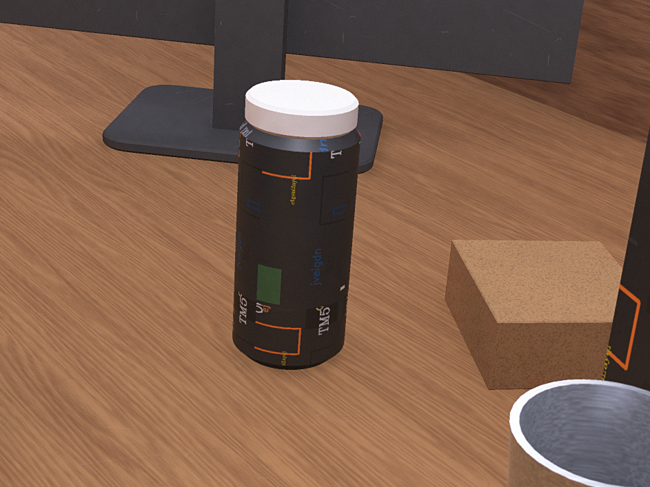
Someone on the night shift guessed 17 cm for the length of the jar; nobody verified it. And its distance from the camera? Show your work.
True size ≈ 15.4 cm
Opposite edges: (291, 369), (301, 80)
Size in the image = √((301 − 291)² + (369 − 80)²) = 289 px
Focal length ≈ 1140 px
Distance from the camera = focal length × true size / size in the image = 1140 × 15.4 / 289 = 60.7 cm
